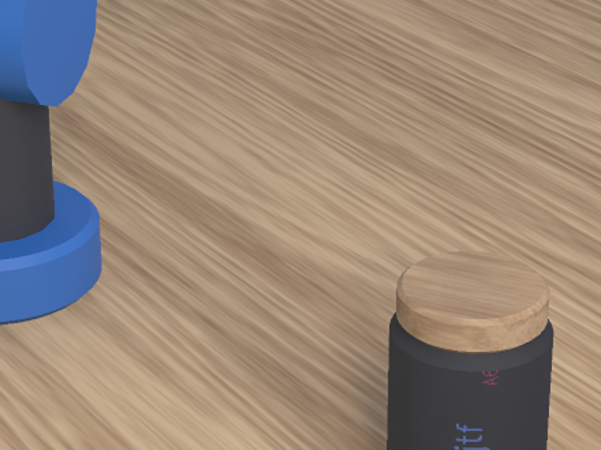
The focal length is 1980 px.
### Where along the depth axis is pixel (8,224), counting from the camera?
about 37.3 inches

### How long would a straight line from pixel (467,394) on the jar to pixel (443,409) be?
about 0.5 inches

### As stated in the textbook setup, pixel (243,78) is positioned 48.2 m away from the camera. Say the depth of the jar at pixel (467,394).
about 29.5 inches

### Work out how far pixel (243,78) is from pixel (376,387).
about 14.6 inches

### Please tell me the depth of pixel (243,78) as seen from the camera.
Roughly 48.2 inches. The 48.2 m figure must have the wrong number or unit.

